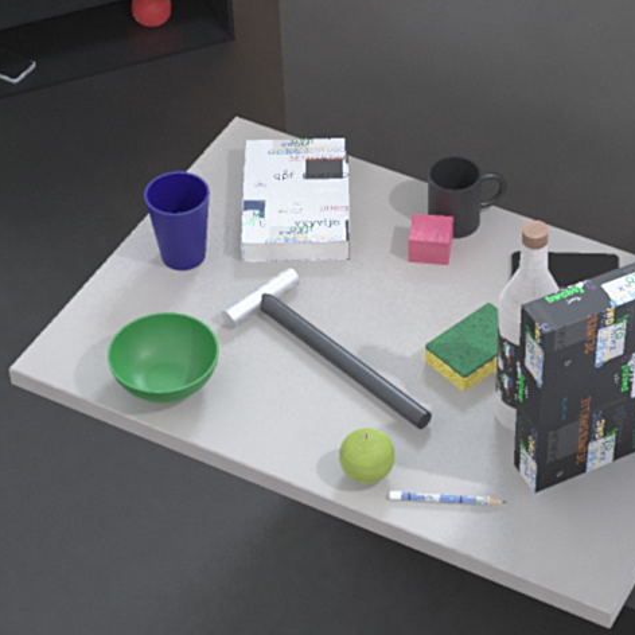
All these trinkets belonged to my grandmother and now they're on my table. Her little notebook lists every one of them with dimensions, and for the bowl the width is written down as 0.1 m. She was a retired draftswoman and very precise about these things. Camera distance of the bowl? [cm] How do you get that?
Actual span = 10.0 cm, as given
Endpoints: (108, 357), (217, 357)
Span in pixels = 217 − 108 = 109 px
Focal length ≈ 2150 px
Distance from the camera = focal length × actual span / span in pixels = 2150 × 10.0 / 109 = 197.2 cm
